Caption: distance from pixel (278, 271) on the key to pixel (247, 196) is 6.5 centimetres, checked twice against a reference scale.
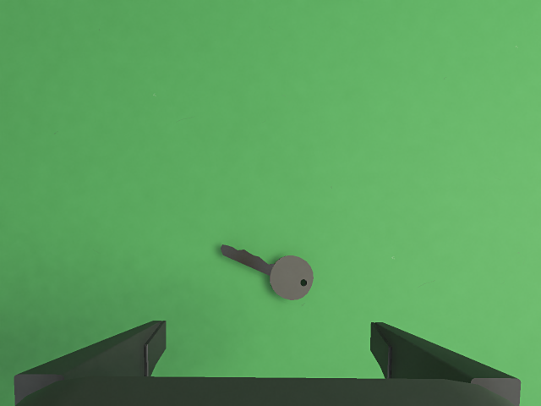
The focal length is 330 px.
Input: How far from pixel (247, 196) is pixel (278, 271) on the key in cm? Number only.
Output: 6.5
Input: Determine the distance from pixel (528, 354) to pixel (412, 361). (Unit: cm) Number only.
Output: 21.3
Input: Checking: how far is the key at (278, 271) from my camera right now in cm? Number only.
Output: 25.4
